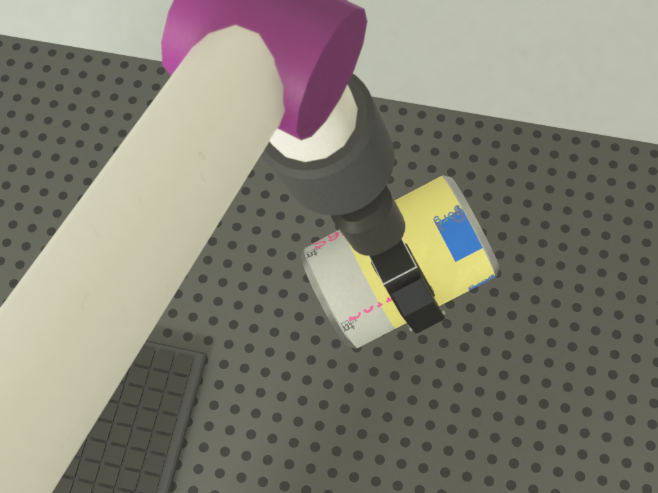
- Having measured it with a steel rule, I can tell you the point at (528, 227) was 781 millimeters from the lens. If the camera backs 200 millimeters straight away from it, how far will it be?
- 981 millimeters.
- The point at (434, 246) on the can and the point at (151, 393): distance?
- ~318 millimeters.
